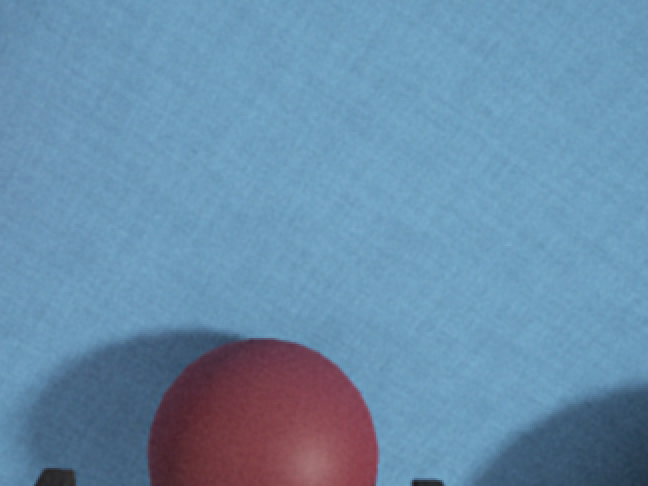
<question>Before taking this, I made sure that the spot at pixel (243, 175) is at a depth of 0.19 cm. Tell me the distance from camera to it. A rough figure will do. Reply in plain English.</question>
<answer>It looks closer to 0.19 m, so I'd double-check that 0.19 cm.</answer>
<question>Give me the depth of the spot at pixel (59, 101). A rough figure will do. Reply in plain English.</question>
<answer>Maybe 0.18 m.</answer>
